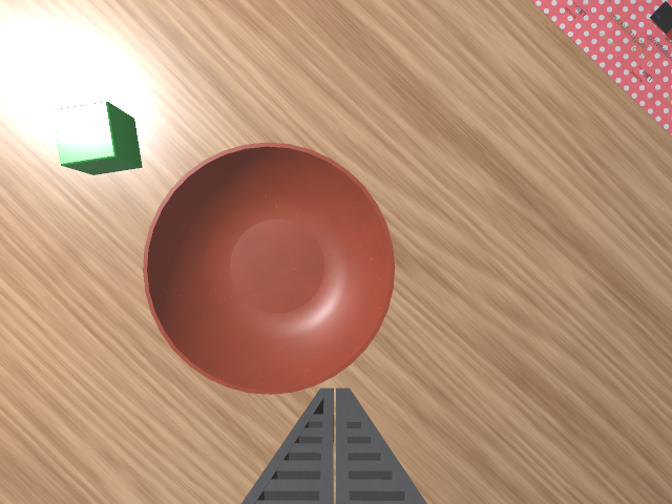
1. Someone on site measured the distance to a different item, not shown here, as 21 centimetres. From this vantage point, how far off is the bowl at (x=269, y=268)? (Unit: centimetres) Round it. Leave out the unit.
33
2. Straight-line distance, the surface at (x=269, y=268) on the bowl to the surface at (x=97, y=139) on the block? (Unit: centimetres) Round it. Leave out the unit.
16
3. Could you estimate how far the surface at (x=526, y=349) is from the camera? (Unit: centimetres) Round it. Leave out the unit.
33
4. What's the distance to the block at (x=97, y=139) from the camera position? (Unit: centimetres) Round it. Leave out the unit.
29
